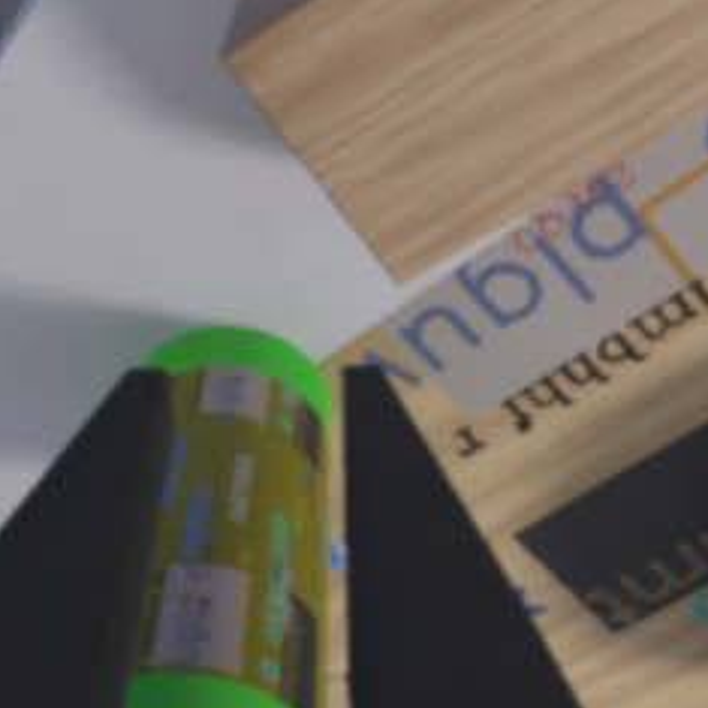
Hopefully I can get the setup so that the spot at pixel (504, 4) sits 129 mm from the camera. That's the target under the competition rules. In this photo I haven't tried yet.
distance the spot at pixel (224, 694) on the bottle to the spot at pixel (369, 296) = 93 mm.
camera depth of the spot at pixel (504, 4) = 133 mm.
